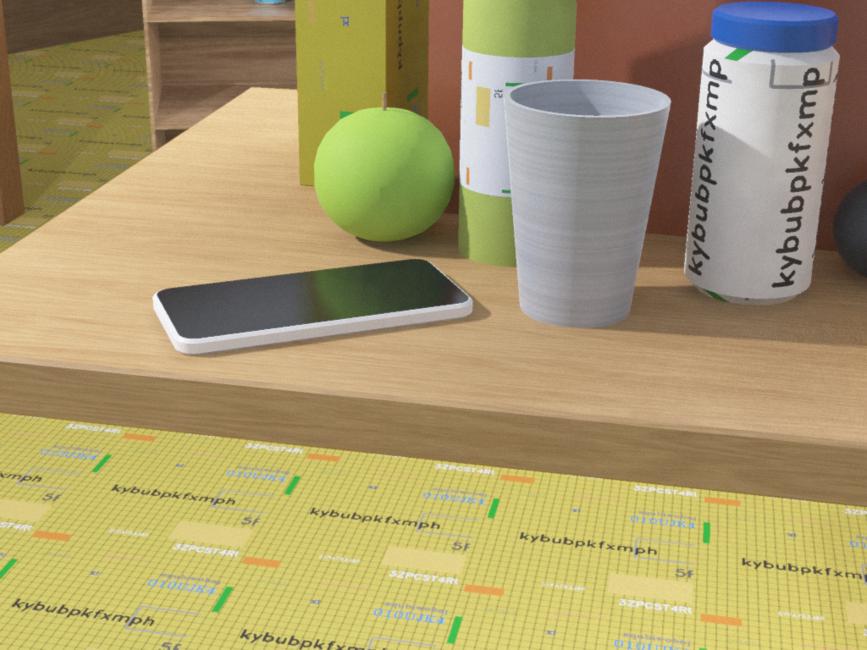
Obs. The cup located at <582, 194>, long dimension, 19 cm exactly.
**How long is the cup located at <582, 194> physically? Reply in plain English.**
The true length of the cup located at <582, 194>, not its pixel size, is 19 cm.

